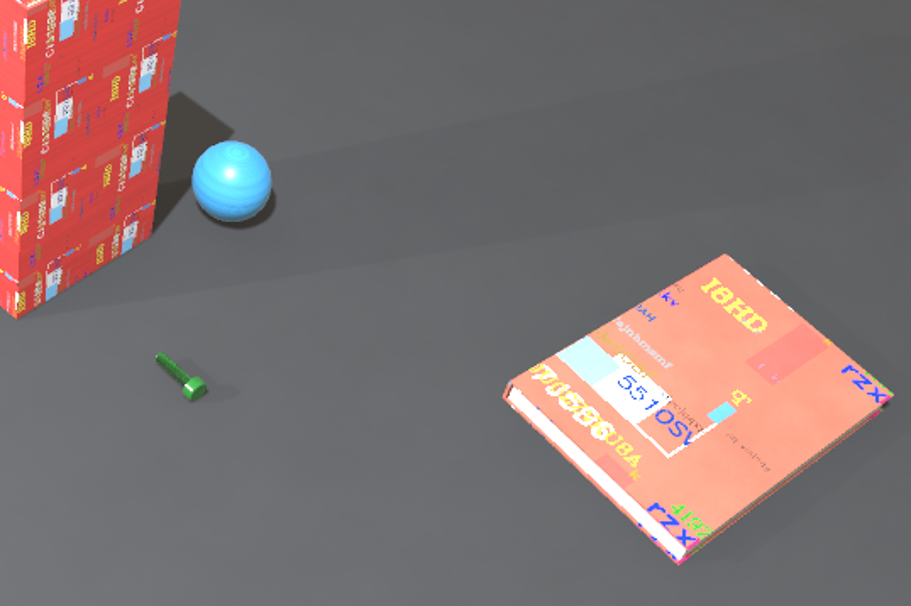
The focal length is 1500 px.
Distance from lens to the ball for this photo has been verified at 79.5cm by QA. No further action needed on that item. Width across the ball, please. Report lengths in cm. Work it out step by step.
Distance from the camera ≈ 79.5 cm (from the question)
Edges: (203, 153), (259, 209)
Size in pixels = sqrt((259 - 203)^2 + (209 - 153)^2) = 79 px
Physical size = distance from the camera * size in pixels / focal length = 79.5 * 79 / 1500 = 4.2 cm
